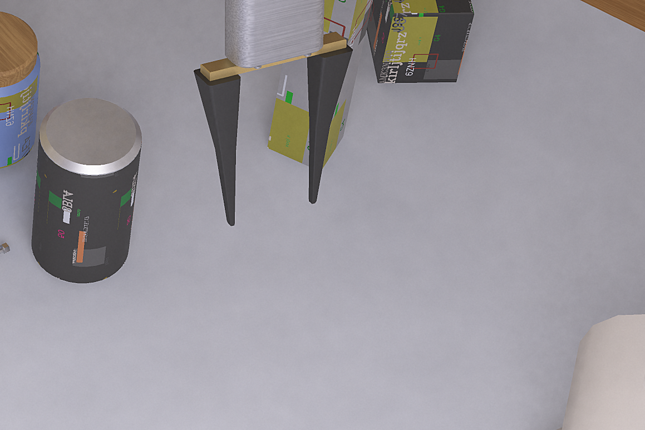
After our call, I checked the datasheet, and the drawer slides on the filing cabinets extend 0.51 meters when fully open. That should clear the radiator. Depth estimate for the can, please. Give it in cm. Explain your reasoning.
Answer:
Physical size ≈ 6.5 cm
Endpoints: (35, 187), (135, 194)
Apparent size = √((135 - 35)² + (194 - 187)²) = 100 px
Focal length ≈ 2430 px
Depth = focal length × physical size / apparent size = 2430 × 6.5 / 100 = 157.9 cm
